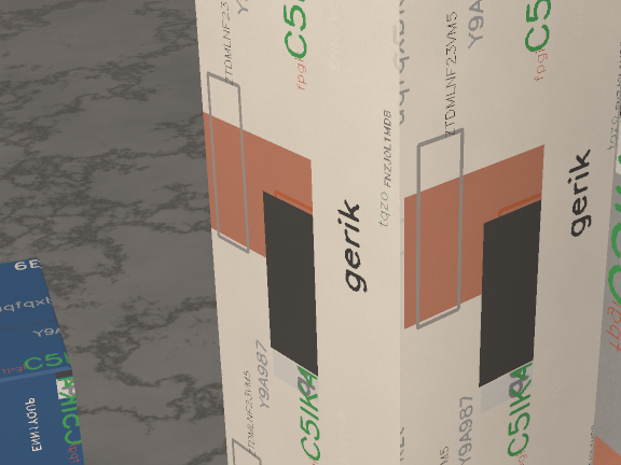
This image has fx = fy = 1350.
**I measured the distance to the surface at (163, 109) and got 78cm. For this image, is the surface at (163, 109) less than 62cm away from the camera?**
no

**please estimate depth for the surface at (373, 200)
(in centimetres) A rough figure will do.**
The depth is 28cm.

